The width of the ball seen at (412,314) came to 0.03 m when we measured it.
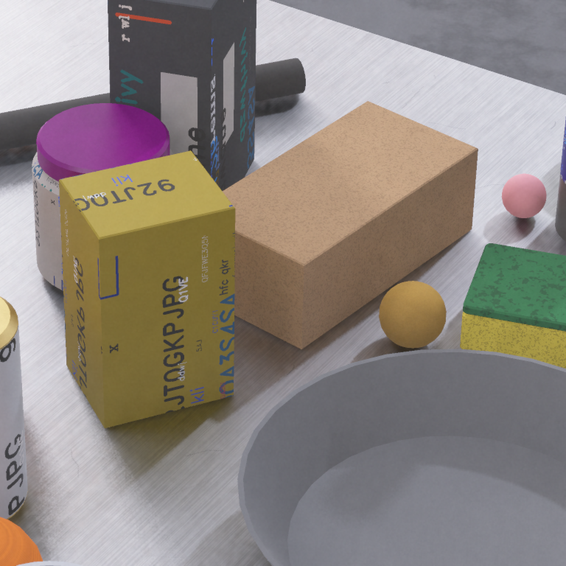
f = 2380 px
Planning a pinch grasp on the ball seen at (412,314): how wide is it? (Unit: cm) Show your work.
Real size ≈ 3.0 cm (as stated)
So the width is 3.0 cm.
